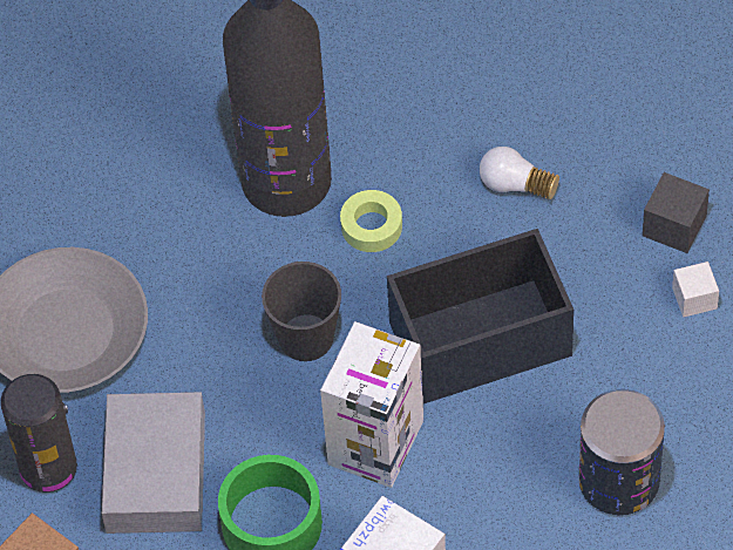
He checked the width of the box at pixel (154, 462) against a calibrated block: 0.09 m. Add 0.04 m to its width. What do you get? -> 0.13 m
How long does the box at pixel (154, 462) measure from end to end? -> 0.13 m
